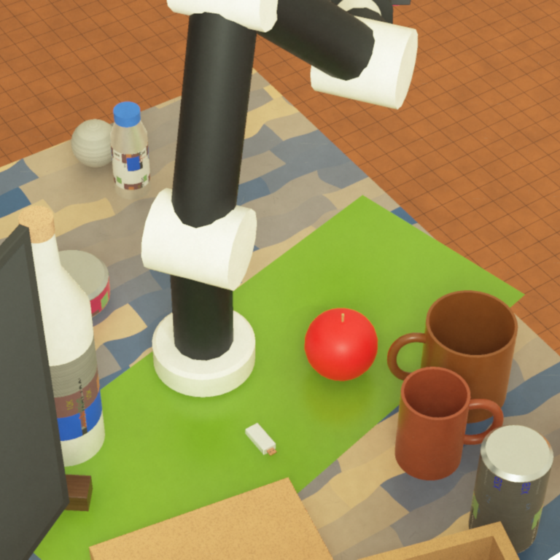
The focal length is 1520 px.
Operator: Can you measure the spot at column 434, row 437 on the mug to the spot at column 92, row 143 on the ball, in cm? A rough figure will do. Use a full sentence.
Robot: A straight line from the spot at column 434, row 437 on the mug to the spot at column 92, row 143 on the ball would be 58 centimeters long.
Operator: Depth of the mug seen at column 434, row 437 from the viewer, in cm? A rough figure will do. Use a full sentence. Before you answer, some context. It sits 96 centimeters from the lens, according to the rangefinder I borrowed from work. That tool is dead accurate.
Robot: The distance from the camera to the mug seen at column 434, row 437 is 96 centimeters.
